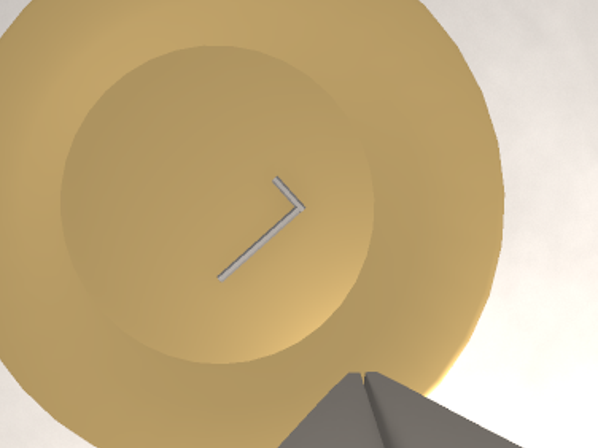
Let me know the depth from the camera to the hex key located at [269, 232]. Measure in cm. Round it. 20 cm
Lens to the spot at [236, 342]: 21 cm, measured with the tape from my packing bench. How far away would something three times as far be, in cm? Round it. 63 cm
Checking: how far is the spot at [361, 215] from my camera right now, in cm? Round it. 21 cm
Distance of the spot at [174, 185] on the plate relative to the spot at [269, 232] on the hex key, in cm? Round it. 5 cm
